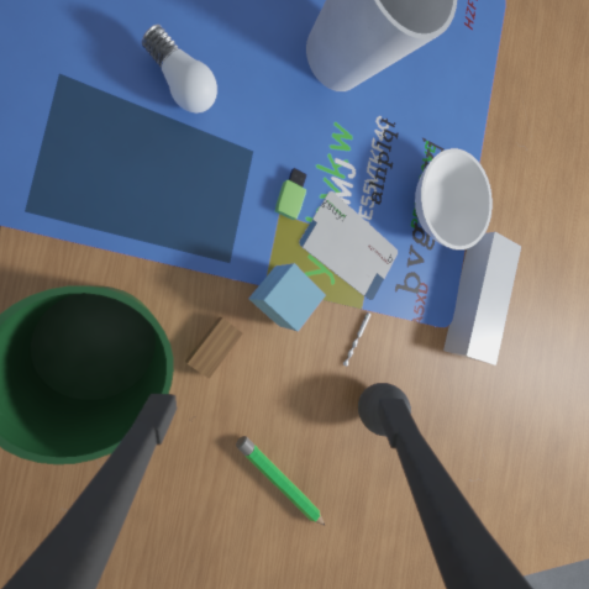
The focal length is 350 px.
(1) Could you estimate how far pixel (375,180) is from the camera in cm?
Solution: 30.4 cm
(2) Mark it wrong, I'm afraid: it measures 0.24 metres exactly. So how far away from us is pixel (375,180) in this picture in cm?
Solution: 24 cm
